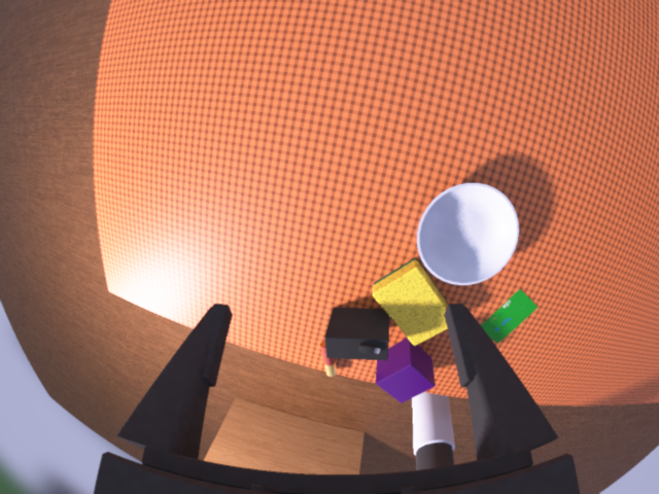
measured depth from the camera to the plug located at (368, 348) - 350 millimetres
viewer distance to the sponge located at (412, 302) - 366 millimetres
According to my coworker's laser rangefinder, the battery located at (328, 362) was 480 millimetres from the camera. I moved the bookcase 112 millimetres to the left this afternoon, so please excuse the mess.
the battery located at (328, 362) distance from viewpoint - 480 millimetres
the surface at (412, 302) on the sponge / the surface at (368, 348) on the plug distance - 86 millimetres
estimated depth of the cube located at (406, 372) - 402 millimetres
